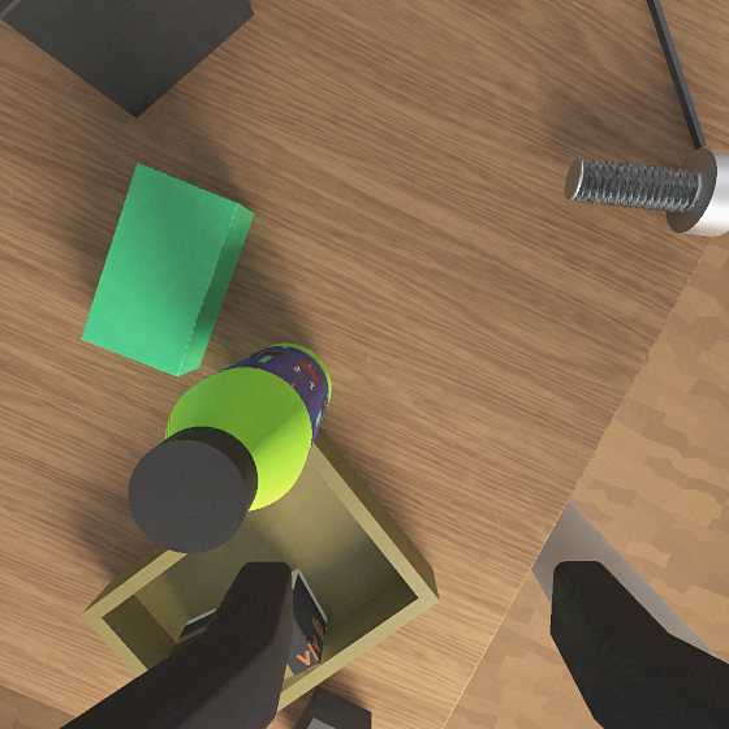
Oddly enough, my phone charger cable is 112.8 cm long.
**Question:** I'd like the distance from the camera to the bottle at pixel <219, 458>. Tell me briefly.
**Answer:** Maybe 12.8 cm.

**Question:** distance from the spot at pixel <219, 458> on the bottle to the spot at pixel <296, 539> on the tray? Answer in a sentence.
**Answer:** It comes to 17.7 cm.

